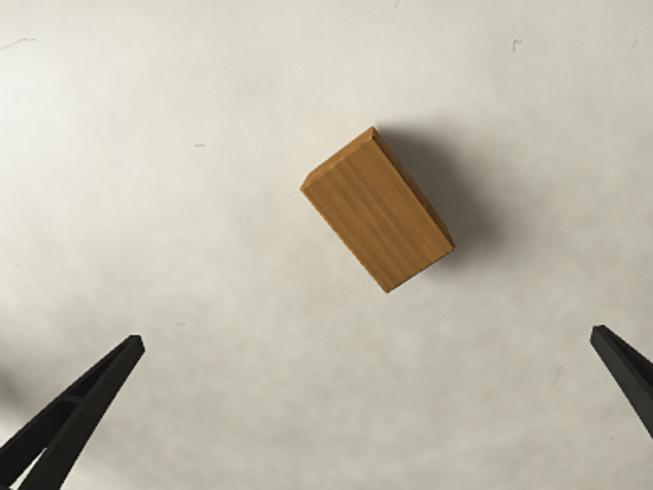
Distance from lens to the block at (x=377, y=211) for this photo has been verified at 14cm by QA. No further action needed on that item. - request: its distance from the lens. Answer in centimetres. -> The depth is 14cm.
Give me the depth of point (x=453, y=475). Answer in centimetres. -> The camera is 22cm from point (x=453, y=475).
